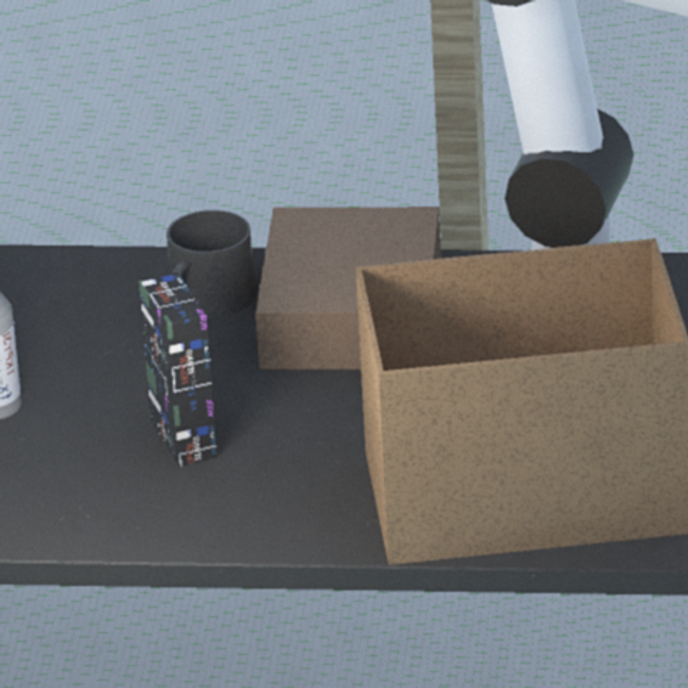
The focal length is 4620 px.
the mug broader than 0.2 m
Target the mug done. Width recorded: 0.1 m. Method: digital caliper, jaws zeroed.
No
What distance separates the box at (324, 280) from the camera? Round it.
5.3 m
